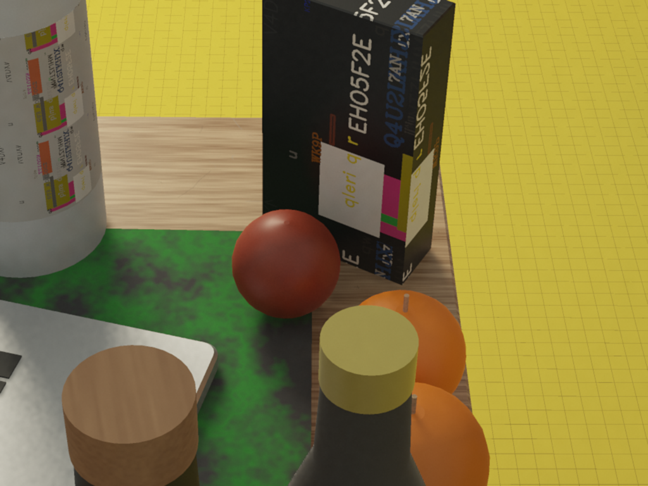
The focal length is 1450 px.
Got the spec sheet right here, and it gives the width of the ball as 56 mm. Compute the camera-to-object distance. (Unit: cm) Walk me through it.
Actual size: about 5.6 cm (from the question)
Edges: (232, 263), (340, 263)
Apparent size = 340 - 232 = 108 px
Distance = focal length * actual size / apparent size = 1450 * 5.6 / 108 = 75.2 cm
